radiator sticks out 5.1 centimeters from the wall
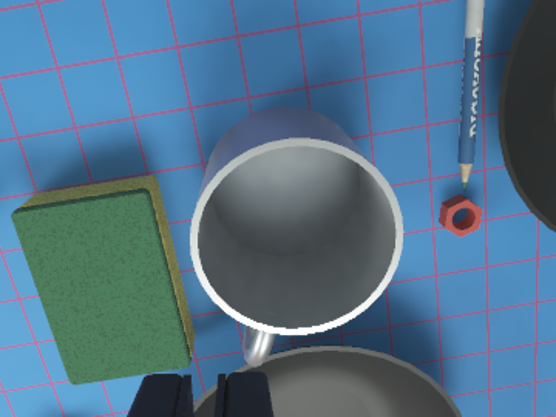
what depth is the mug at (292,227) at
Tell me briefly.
Close to 28.3 centimeters.
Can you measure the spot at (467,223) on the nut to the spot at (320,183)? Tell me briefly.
approx 8.6 centimeters
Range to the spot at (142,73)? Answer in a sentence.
It's roughly 25.4 centimeters from the lens.
